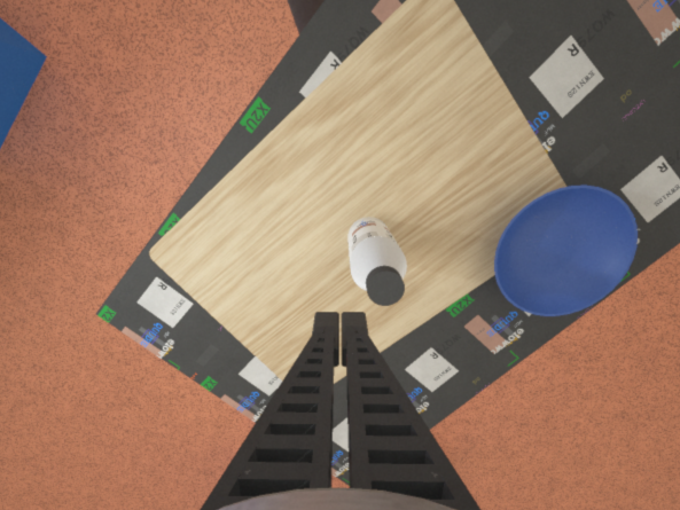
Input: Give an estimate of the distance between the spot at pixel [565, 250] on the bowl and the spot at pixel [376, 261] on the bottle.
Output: 0.286 m
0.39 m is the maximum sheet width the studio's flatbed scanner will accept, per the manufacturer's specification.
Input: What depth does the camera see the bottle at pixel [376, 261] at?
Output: 0.265 m
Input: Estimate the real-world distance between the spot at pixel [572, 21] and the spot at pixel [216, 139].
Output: 1.12 m
